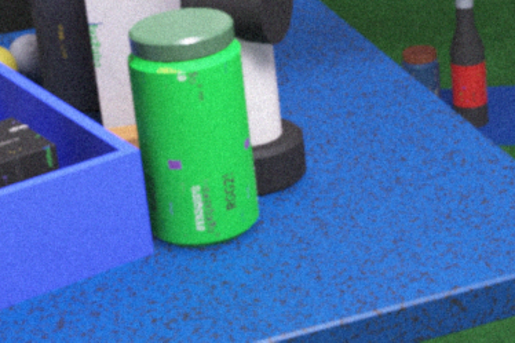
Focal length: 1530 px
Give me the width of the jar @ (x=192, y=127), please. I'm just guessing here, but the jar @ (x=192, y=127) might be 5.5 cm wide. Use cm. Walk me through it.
Distance ≈ 101.3 cm
Edge pixels: (138, 135), (249, 120)
Size in pixels = √((249 - 138)² + (135 - 120)²) = 112 px
True size = distance · size in pixels / focal length = 101.3 · 112 / 1530 = 7.4 cm
